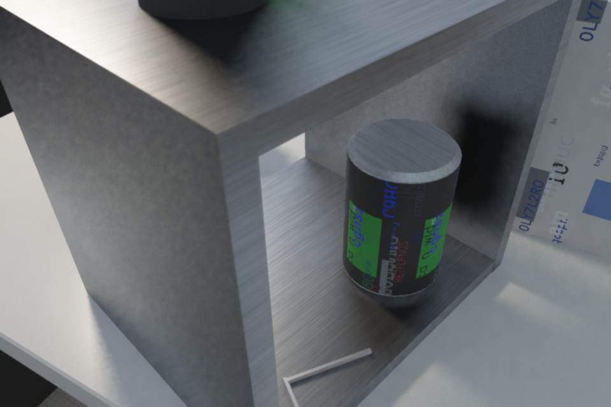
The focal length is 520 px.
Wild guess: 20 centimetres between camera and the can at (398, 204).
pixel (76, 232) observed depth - 33.6 centimetres
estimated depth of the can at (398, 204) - 32.6 centimetres
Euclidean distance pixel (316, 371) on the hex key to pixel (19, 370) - 86.7 centimetres
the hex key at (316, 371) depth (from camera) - 33.2 centimetres
